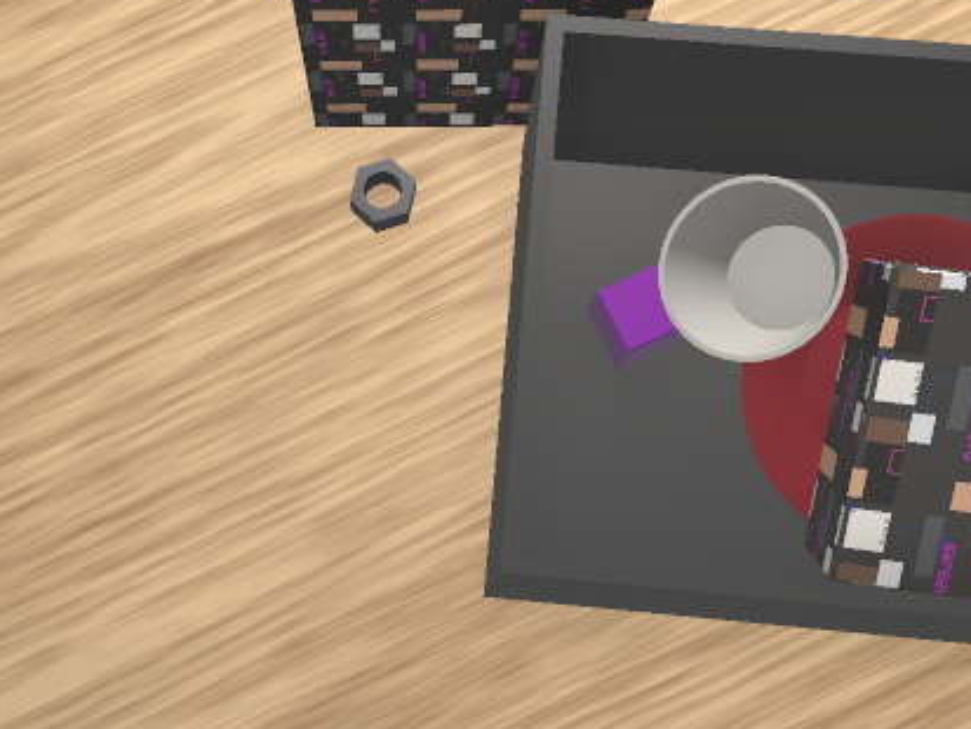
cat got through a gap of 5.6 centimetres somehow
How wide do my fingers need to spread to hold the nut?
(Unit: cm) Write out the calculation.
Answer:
Depth ≈ 83.7 cm
Edges: (353, 187), (412, 202)
Size in pixels = √((412 - 353)² + (202 - 187)²) = 61 px
Focal length ≈ 1300 px
Real size = depth × size in pixels / focal length = 83.7 × 61 / 1300 = 3.9 cm
